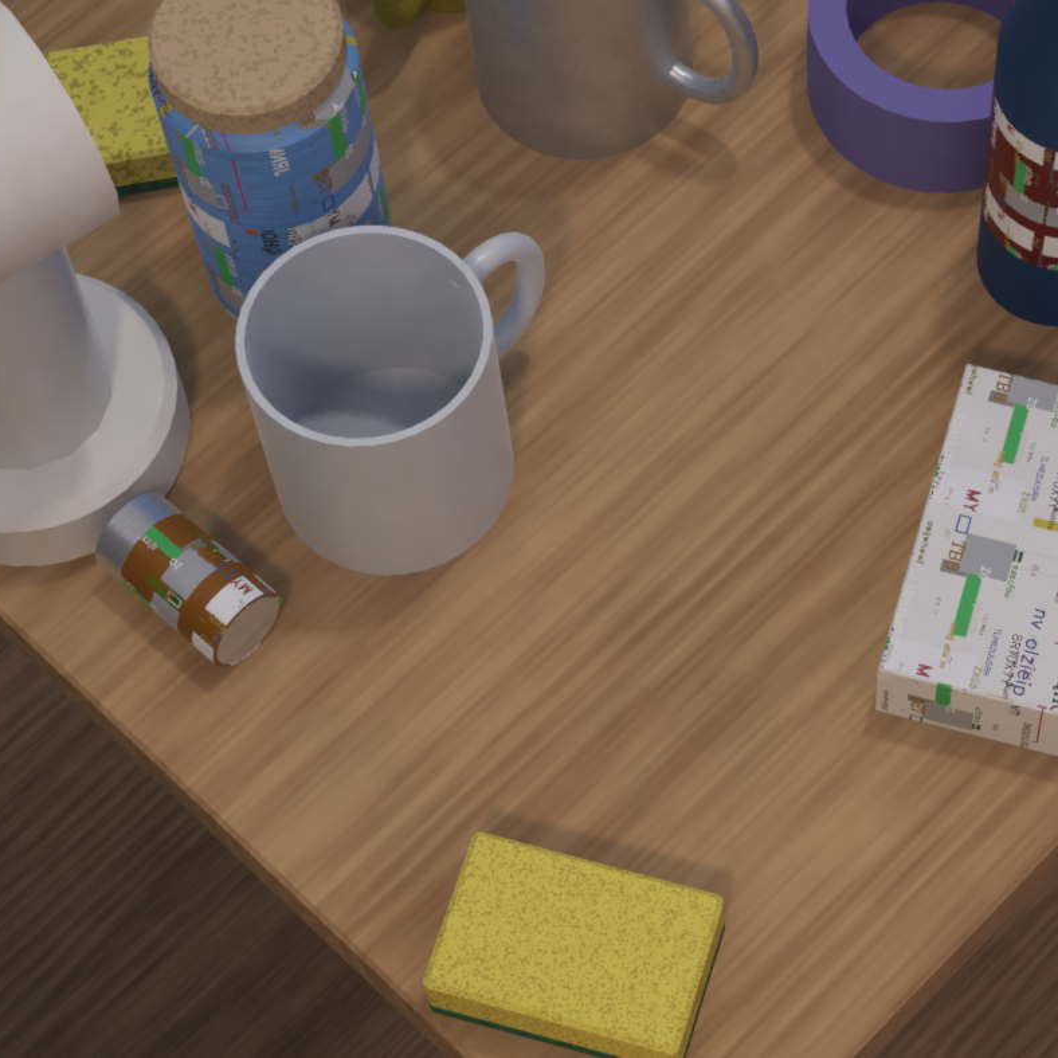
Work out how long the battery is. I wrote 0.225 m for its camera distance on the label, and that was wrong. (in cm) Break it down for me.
Depth ≈ 112.4 cm
Edge pixels: (114, 515), (260, 641)
Size in pixels = √((260 - 114)² + (641 - 515)²) = 193 px
Focal length ≈ 3180 px
Physical size = depth × size in pixels / focal length = 112.4 × 193 / 3180 = 6.8 cm
